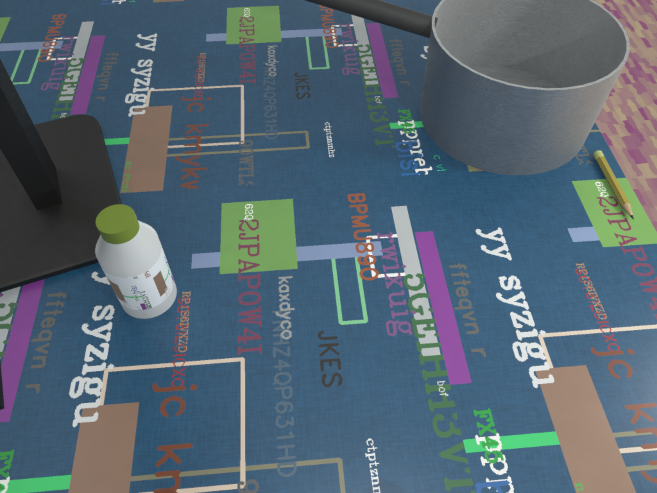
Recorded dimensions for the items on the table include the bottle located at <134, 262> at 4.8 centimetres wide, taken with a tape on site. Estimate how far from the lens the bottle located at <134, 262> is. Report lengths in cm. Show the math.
Real size ≈ 4.8 cm (as stated)
Edge pixels: (106, 274), (161, 247)
Apparent size = √((161 - 106)² + (274 - 247)²) = 61 px
Focal length ≈ 580 px
Distance from the camera = focal length · real size / apparent size = 580 · 4.8 / 61 = 45.6 cm
